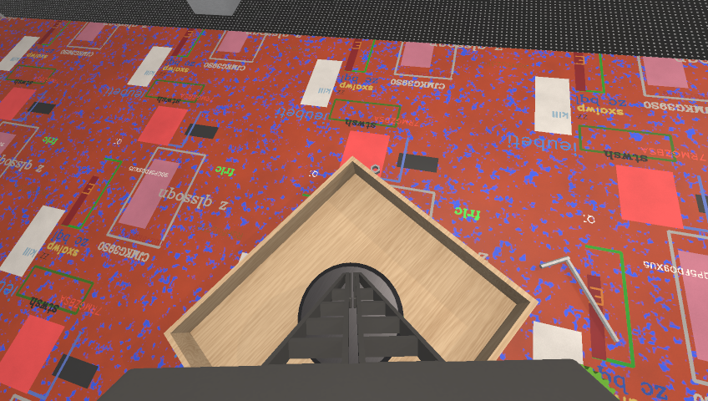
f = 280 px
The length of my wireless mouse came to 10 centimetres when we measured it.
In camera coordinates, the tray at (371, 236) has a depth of 28.1 centimetres.
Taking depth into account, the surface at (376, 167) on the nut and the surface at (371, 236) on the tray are 7.8 centimetres apart.
